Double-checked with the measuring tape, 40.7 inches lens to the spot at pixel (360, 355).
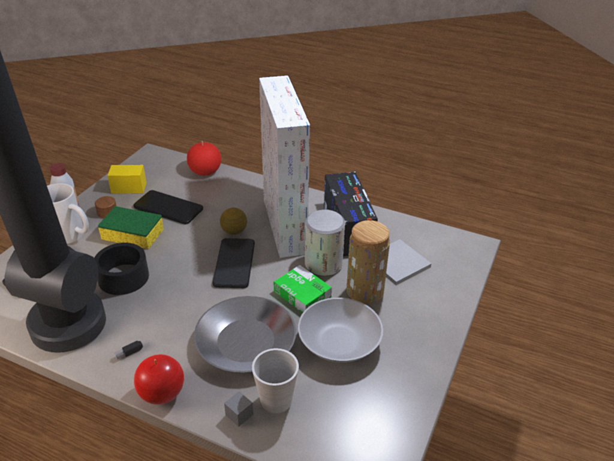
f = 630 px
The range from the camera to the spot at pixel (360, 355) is 40.7 inches.
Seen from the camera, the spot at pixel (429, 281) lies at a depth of 47.1 inches.
